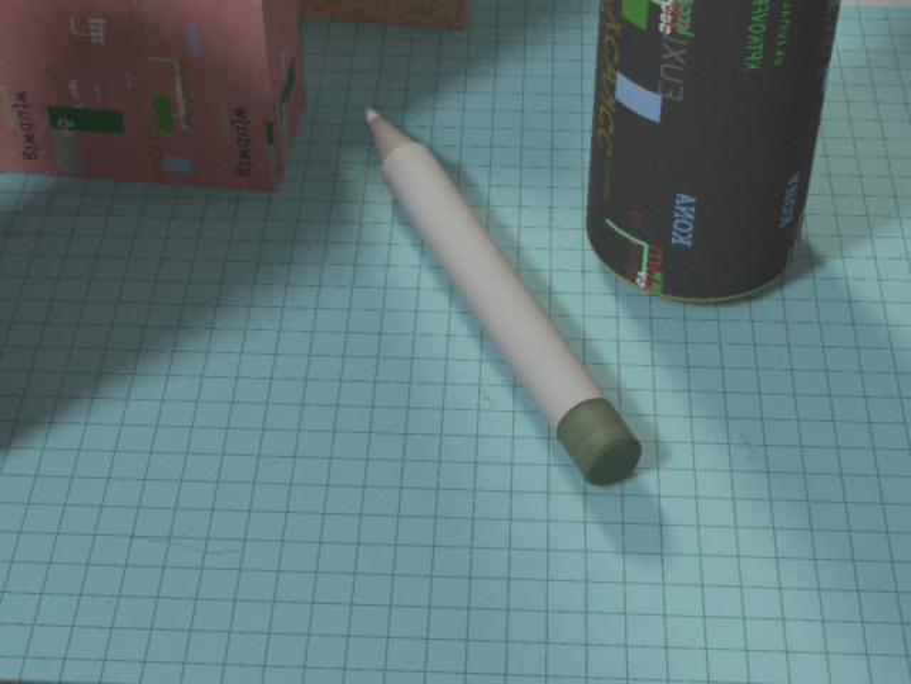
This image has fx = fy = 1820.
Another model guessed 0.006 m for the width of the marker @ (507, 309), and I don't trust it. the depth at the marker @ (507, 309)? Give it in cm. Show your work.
Real span ≈ 1.4 cm
Edges: (470, 309), (518, 276)
Span in the image = sqrt((518 - 470)^2 + (309 - 276)^2) = 58 px
Distance from the camera = focal length * real span / span in the image = 1820 * 1.4 / 58 = 43.9 cm
